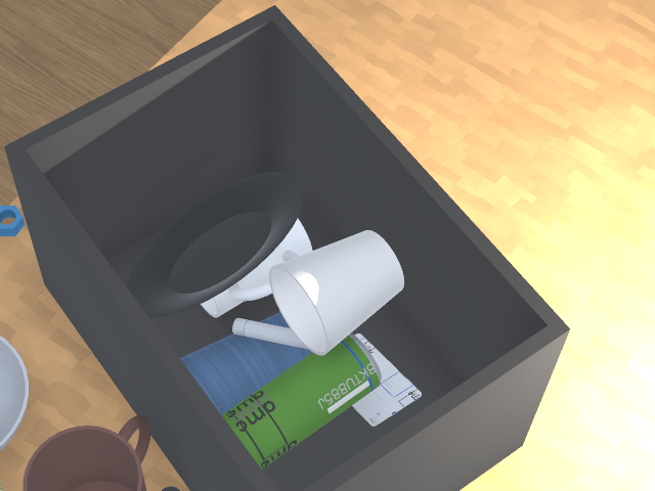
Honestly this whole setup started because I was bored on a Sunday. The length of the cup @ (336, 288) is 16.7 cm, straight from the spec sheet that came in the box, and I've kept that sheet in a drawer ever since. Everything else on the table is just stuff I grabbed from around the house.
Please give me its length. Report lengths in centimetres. You said it's 16.7 cm.
